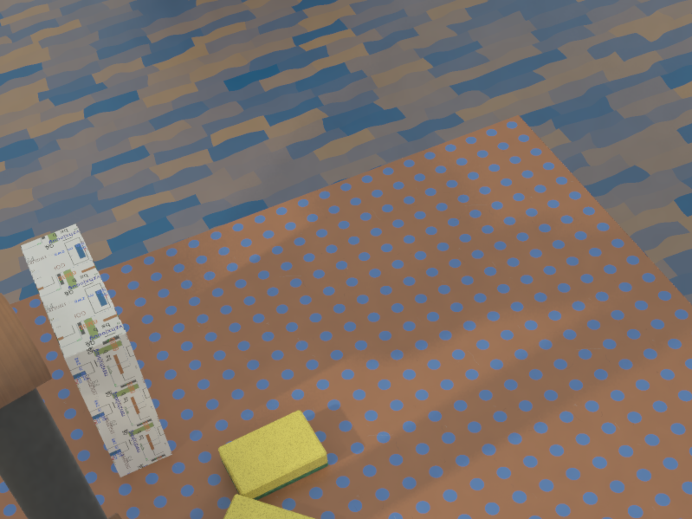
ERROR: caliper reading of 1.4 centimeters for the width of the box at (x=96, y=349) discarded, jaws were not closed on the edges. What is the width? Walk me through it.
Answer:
Depth ≈ 91.1 cm
Edges: (67, 362), (127, 337)
Span in the image = √((127 - 67)² + (362 - 337)²) = 65 px
Focal length ≈ 1010 px
Real span = depth · span in the image / focal length = 91.1 · 65 / 1010 = 5.9 cm
